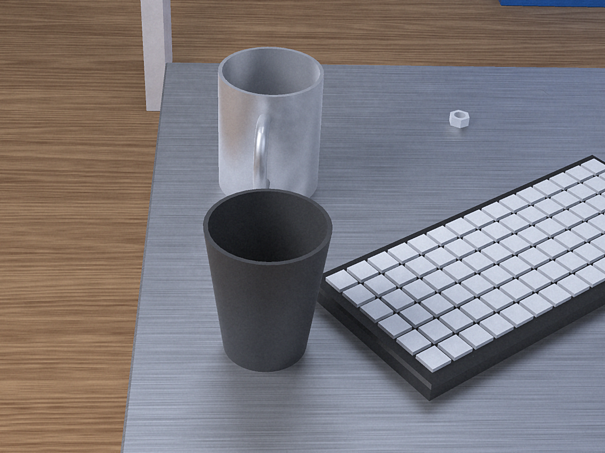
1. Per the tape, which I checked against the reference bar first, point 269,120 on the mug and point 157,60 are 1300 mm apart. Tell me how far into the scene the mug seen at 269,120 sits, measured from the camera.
about 714 mm
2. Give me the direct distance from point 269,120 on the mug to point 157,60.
1300 mm
